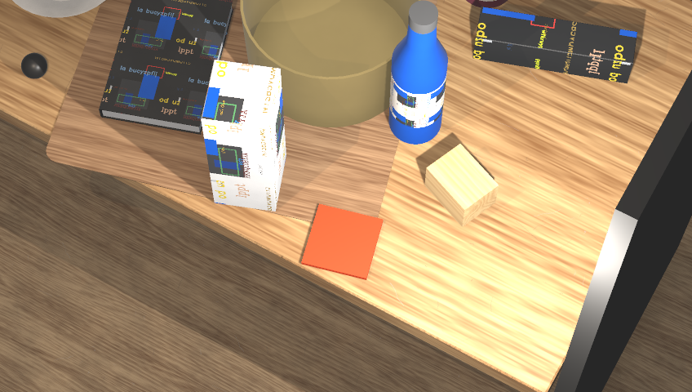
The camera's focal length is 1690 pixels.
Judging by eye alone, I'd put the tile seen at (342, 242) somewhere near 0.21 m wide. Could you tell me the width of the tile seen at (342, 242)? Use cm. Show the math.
Depth ≈ 185.6 cm
Edge pixels: (310, 233), (375, 249)
Apparent span = √((375 - 310)² + (249 - 233)²) = 67 px
Actual span = depth × apparent span / focal length = 185.6 × 67 / 1690 = 7.4 cm
